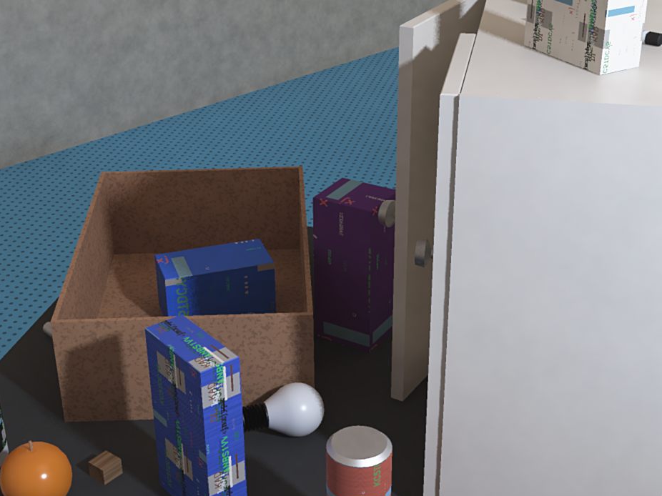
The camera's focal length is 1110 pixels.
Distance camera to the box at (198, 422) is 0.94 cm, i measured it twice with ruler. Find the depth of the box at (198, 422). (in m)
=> About 0.94 m, going by the photo. Is 0.94 cm a typo?
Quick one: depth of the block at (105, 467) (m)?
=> 1.06 m
